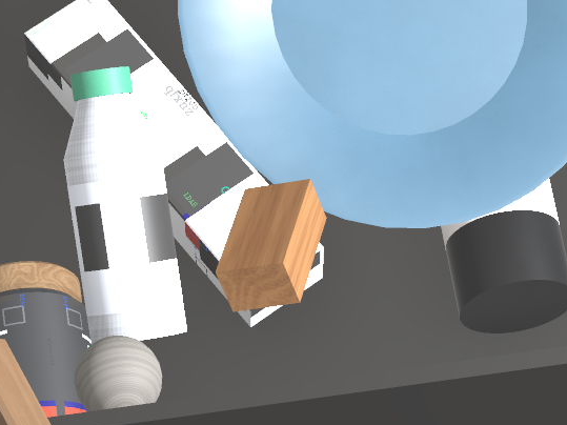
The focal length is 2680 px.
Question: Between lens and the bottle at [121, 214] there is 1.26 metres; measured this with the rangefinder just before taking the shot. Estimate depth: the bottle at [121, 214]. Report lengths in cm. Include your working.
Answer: Distance from the camera ≈ 126.0 cm (given)
There's nothing to calculate: the depth is 126.0 cm.
